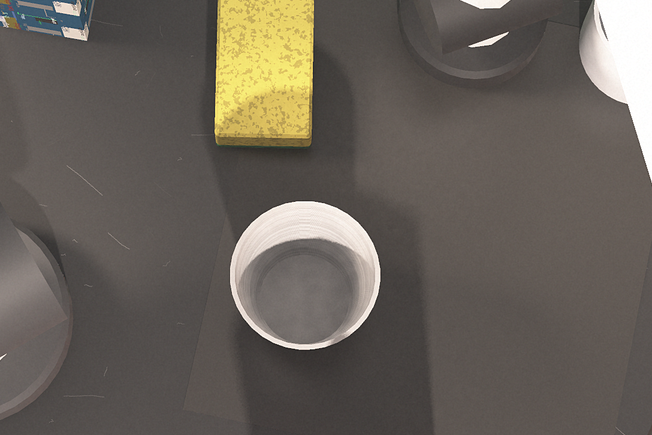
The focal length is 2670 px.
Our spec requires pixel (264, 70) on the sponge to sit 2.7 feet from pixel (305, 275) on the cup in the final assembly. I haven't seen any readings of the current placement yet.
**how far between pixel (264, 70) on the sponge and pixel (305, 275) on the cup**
Approximately 0.4 feet.

